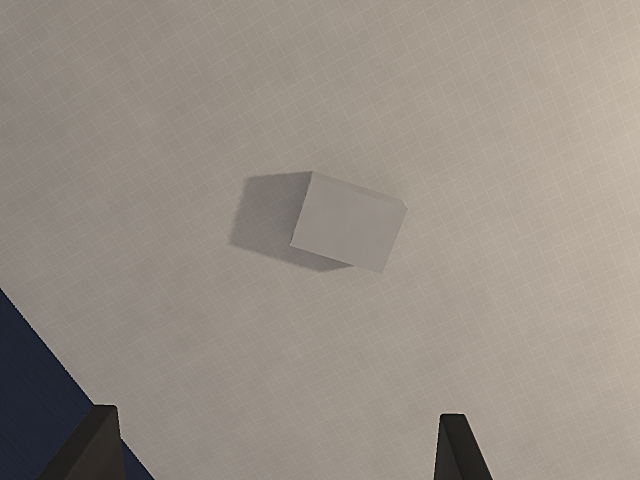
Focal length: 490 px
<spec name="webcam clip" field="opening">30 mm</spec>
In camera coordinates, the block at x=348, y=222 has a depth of 310 mm.
